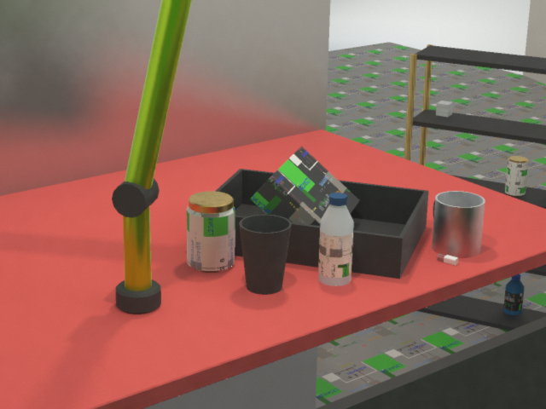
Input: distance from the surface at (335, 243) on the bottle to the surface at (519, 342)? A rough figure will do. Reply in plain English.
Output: approx 0.5 m
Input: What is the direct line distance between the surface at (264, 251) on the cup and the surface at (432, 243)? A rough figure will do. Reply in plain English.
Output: About 0.4 m apart.
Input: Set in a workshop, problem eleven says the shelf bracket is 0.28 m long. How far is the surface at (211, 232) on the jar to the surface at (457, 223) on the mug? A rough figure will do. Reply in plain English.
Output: That's roughly 0.4 m.
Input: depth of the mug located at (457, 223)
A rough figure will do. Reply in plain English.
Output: It's about 1.9 m away.
